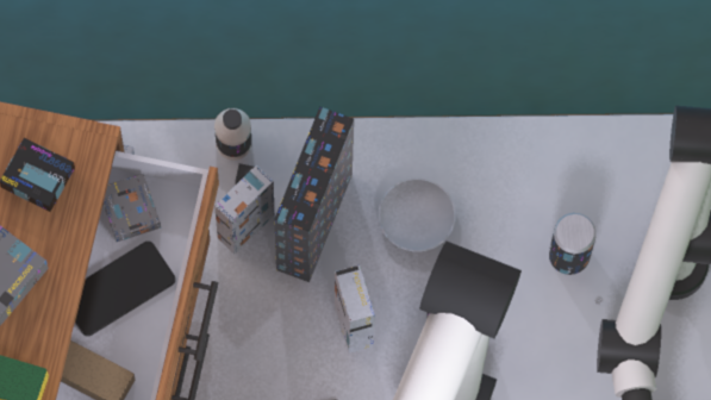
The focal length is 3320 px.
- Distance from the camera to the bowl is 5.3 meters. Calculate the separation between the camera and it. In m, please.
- 5.3 meters
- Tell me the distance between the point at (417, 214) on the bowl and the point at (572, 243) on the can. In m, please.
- 0.3 meters
